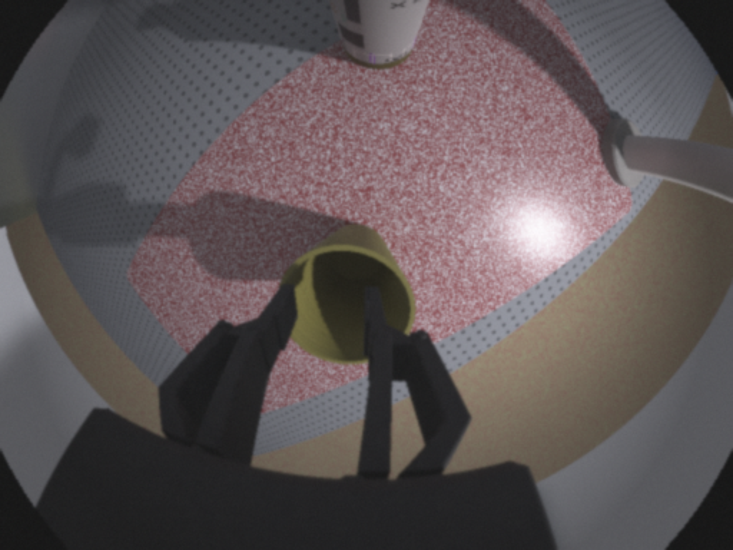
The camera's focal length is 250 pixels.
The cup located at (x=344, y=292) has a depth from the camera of 9.2 inches.
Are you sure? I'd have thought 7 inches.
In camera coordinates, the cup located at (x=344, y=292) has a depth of 9.2 inches.
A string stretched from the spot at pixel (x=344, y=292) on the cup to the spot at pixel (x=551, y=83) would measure 12.6 inches.
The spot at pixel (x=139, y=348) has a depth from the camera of 13.4 inches.
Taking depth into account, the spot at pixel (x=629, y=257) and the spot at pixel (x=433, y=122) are 60.6 inches apart.
